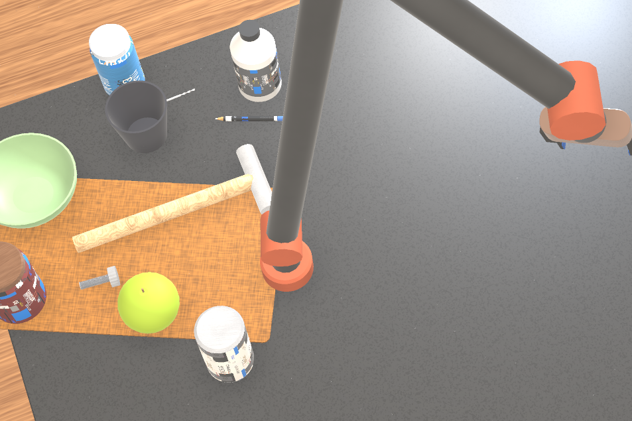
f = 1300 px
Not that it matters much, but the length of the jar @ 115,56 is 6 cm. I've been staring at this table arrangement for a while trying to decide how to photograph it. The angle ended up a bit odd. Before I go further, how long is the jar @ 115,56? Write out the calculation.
Actual size = 6.0 cm (your figure)
No estimate is needed, so the answer is 6.0 cm.
